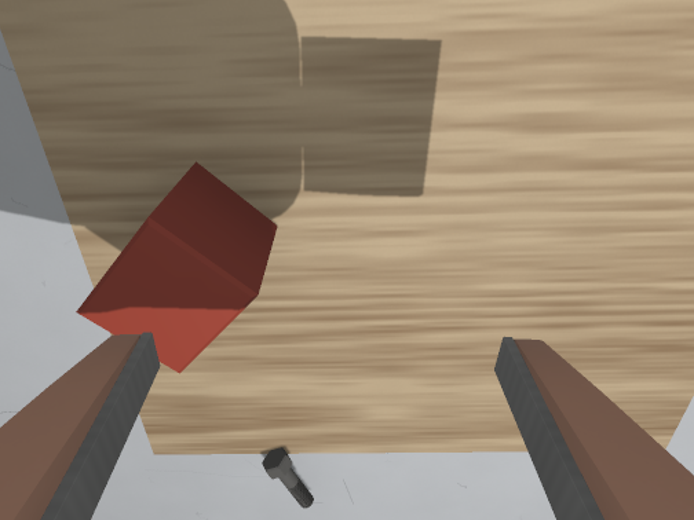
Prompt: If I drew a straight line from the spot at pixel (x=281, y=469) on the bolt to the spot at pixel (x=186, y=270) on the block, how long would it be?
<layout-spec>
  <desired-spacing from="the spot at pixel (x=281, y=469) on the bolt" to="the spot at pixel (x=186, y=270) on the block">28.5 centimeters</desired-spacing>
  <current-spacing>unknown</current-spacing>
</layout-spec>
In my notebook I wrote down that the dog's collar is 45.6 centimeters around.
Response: 13.8 centimeters

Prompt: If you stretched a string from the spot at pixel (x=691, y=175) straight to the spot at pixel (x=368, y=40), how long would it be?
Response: 11.8 centimeters

